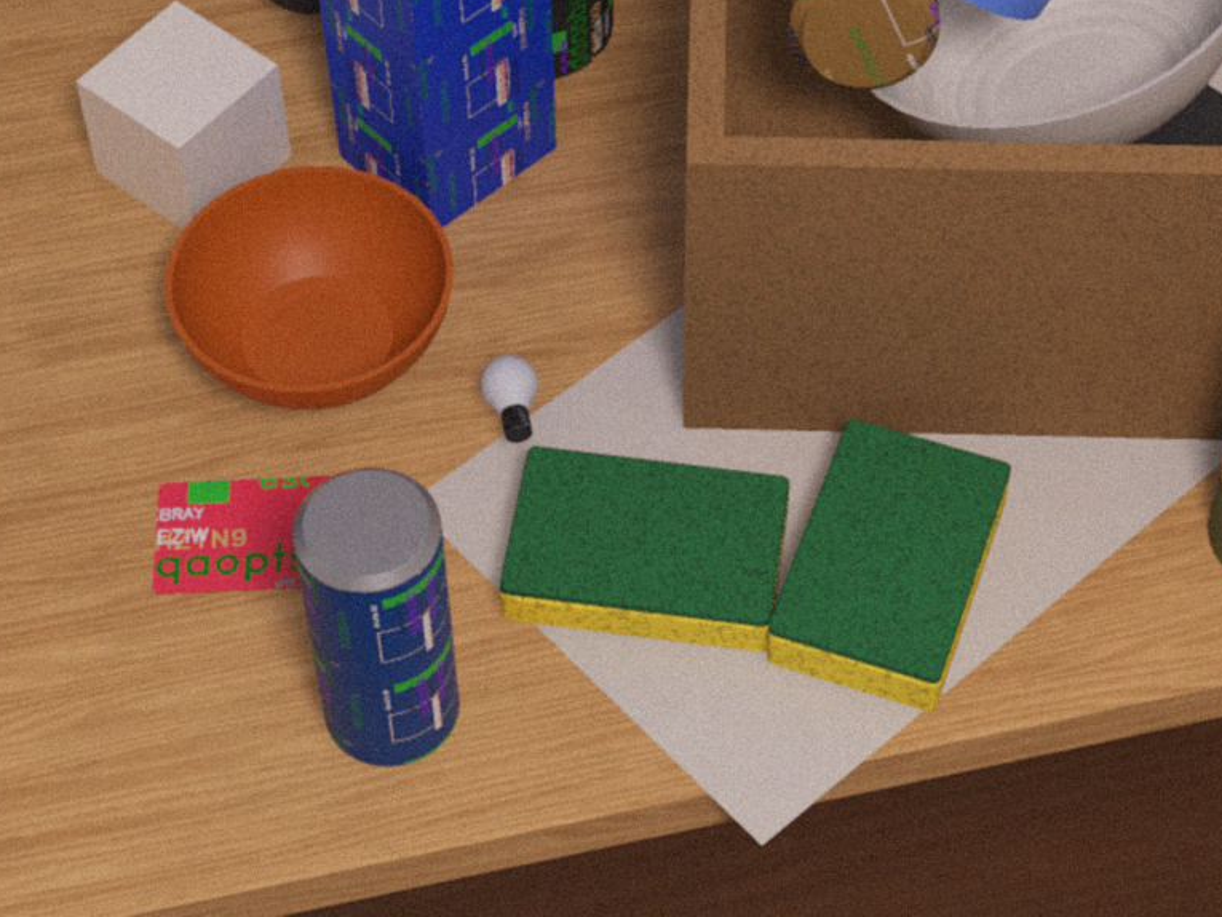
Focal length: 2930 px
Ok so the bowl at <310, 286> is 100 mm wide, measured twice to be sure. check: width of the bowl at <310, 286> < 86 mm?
No.
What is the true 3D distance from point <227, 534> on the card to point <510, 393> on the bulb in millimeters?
109 mm.
